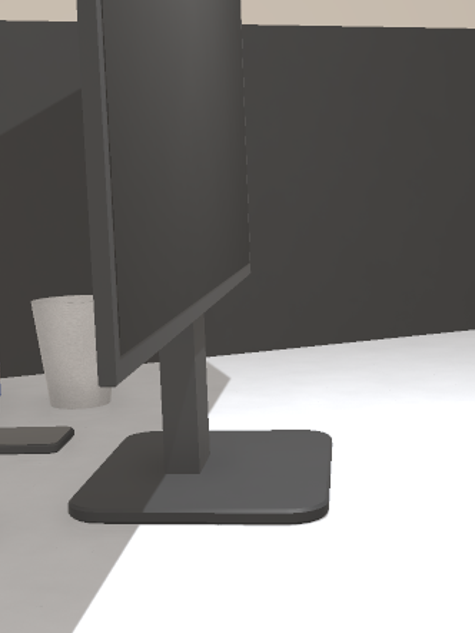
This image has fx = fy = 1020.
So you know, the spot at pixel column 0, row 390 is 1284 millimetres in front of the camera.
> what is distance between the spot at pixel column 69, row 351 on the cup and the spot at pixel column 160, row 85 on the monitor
575 millimetres
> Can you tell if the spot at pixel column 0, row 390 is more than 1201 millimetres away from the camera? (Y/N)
Y
